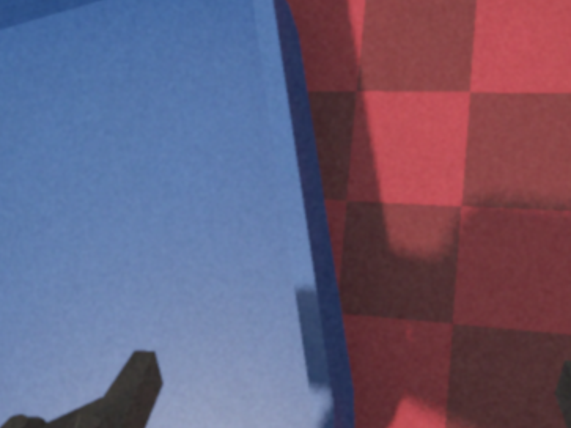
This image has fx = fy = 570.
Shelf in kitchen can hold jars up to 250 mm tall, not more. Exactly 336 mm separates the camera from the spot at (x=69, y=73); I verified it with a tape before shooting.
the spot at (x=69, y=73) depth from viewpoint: 336 mm
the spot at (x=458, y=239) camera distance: 259 mm
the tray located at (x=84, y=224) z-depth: 315 mm
